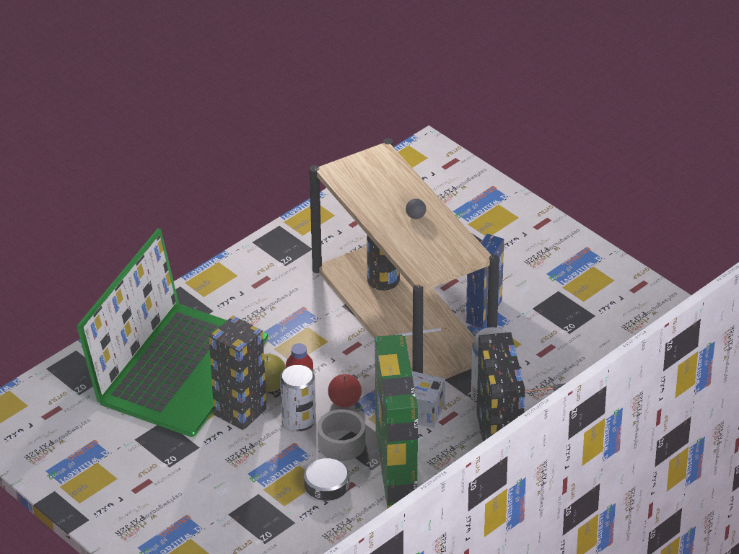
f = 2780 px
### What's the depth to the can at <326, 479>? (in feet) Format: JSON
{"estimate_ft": 17}

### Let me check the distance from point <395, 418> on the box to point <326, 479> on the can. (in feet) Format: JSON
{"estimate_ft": 0.8}

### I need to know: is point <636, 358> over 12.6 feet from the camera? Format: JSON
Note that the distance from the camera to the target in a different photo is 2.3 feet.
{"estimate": true}

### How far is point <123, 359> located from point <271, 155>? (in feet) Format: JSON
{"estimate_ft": 5.2}

